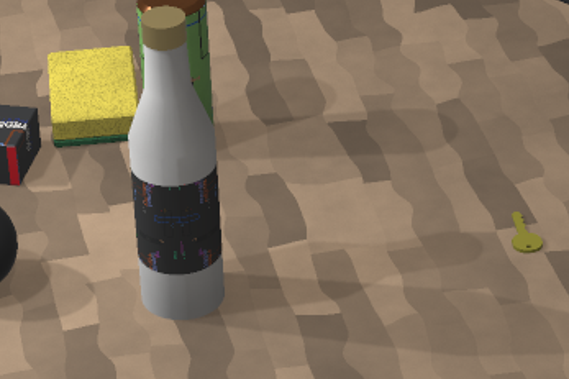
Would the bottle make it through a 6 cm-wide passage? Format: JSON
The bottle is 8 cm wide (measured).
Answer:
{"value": false}
